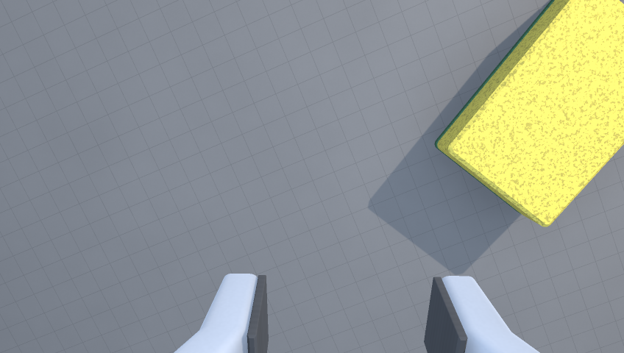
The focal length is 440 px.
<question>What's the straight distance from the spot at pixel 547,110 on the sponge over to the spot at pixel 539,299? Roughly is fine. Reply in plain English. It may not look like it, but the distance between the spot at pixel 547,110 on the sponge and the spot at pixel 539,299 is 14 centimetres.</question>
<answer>That's given as 14 centimetres.</answer>
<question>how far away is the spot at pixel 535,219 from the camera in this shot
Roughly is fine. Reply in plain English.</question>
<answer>Depth: 27 centimetres.</answer>
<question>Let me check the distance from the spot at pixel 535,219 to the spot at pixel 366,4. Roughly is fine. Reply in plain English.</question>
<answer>17 centimetres</answer>
